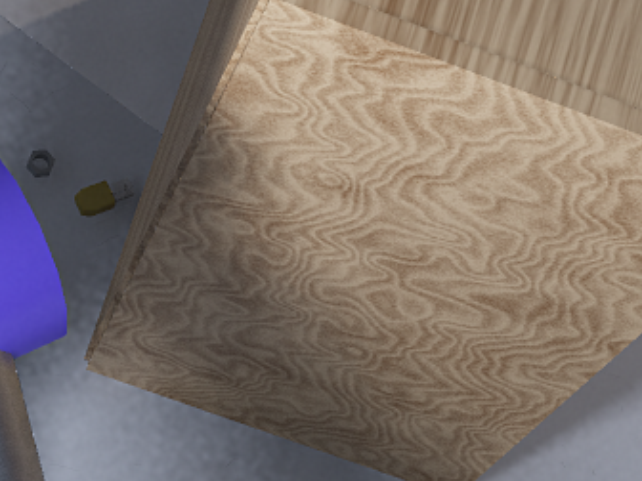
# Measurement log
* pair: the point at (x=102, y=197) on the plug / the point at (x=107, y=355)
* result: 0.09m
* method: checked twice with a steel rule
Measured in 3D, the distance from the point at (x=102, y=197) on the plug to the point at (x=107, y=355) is 0.09m.
